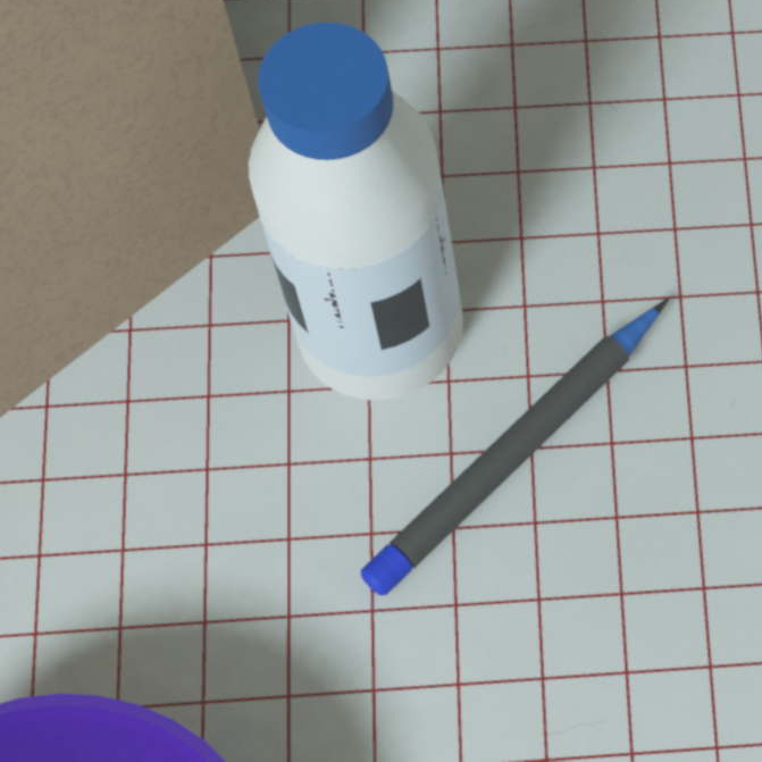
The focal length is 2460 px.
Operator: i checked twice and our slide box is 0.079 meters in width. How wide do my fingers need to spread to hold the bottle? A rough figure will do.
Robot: 0.04 meters
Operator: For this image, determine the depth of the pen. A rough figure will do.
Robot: 0.66 meters
